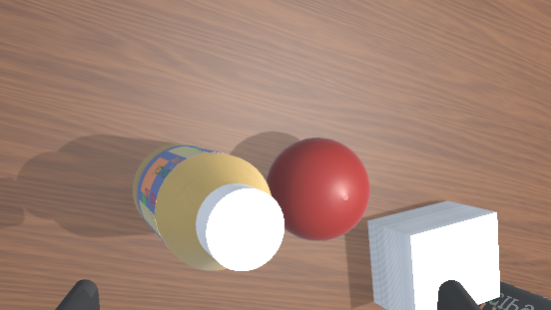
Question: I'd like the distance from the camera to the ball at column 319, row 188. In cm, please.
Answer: About 23.9 centimeters.

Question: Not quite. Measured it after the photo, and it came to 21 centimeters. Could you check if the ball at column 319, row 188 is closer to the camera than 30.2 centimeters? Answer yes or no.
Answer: Yes.

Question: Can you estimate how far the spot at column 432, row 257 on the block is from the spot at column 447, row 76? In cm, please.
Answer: About 11.2 centimeters.

